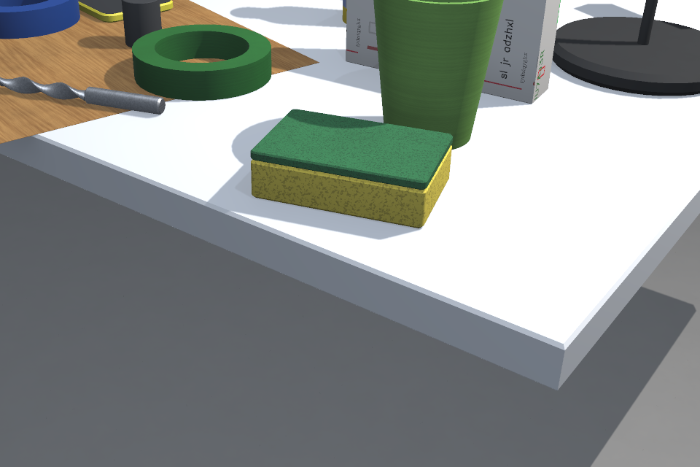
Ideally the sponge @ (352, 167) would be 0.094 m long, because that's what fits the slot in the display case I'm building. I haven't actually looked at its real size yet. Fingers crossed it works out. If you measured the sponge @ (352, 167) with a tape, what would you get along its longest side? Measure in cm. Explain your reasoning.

Distance from the camera ≈ 58.8 cm
Endpoints: (251, 151), (446, 183)
Size in pixels = sqrt((446 - 251)^2 + (183 - 151)^2) = 198 px
Focal length ≈ 940 px
Physical size = distance from the camera * size in pixels / focal length = 58.8 * 198 / 940 = 12.4 cm
